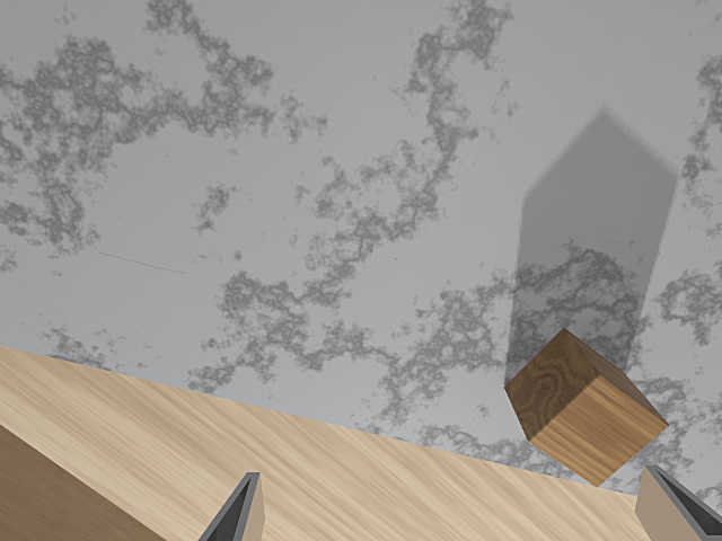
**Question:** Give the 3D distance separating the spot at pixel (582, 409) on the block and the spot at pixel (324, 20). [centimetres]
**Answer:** 16.2 centimeters.

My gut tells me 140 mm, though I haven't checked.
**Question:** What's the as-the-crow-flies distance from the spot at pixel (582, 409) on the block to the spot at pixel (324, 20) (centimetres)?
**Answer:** 16.2 centimeters.

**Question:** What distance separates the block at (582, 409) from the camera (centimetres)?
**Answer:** 19.1 centimeters.

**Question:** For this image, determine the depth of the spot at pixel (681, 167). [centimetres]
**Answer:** 19.7 centimeters.

